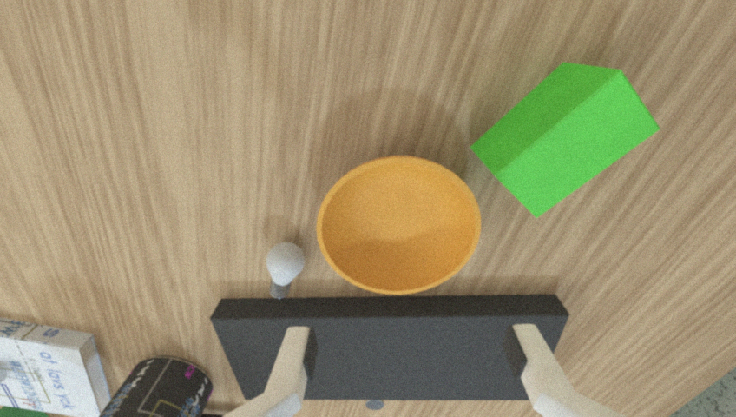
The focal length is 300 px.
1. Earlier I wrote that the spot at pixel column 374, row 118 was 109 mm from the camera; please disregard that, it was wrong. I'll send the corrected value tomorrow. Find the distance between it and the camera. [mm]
168 mm
